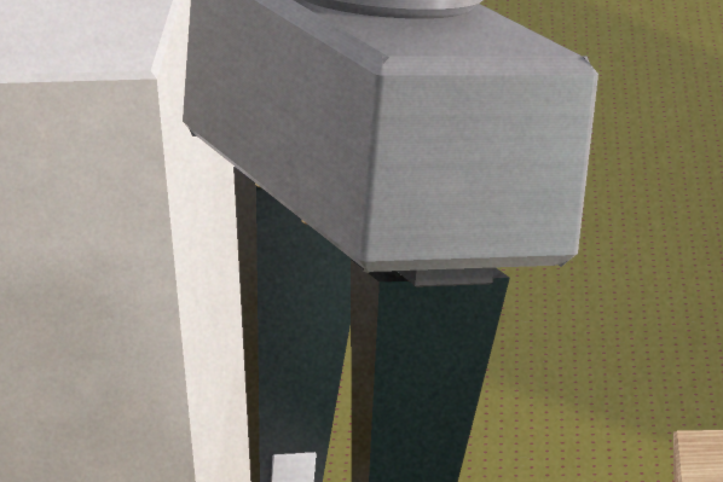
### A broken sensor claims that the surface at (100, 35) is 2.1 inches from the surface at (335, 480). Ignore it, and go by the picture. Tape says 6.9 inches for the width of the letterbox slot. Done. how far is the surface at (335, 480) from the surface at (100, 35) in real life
About 49.5 inches.

